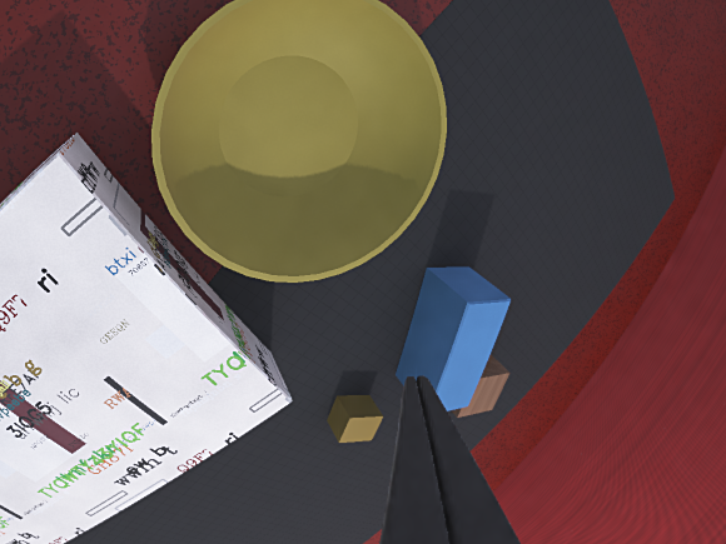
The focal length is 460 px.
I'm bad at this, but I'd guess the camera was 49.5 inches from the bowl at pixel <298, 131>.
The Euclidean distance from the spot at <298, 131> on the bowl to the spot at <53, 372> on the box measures 5.9 inches.
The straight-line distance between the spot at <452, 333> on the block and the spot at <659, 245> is 11.9 inches.
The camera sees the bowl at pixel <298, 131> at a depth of 7.7 inches.
